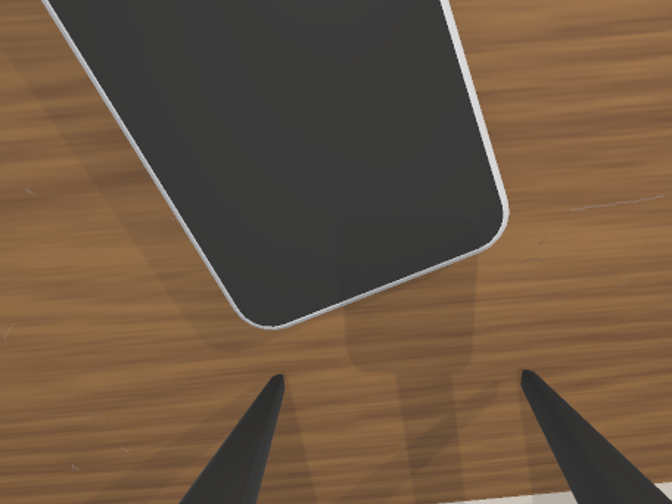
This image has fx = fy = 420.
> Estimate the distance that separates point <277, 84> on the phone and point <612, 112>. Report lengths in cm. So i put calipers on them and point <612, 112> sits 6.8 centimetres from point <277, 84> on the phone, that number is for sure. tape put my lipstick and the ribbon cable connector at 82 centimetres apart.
6.8 centimetres.
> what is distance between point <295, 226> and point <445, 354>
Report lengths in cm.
5.1 centimetres.
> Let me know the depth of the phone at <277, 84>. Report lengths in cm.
7.7 centimetres.
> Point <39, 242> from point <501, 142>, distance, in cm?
10.3 centimetres.
